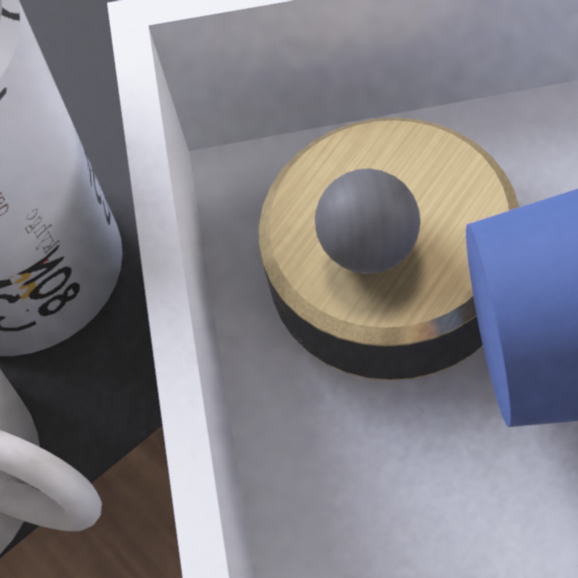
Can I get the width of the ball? Just about 0.03 metres.
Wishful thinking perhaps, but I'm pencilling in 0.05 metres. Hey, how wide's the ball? Approximately 0.03 metres.
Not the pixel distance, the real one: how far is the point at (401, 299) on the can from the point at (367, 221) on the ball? About 0.03 metres.
